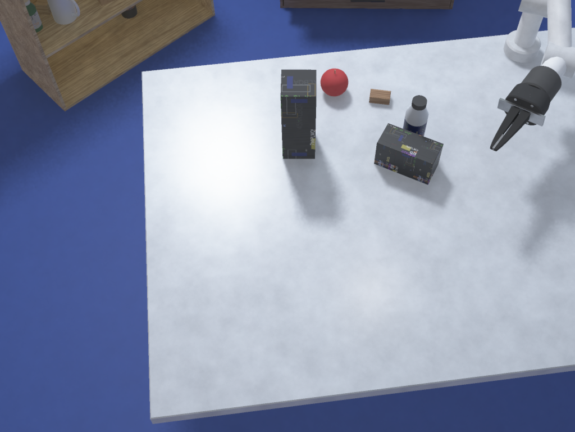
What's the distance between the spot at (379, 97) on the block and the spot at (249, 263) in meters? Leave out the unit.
0.5
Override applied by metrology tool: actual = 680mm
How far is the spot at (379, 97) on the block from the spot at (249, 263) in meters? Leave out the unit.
0.68
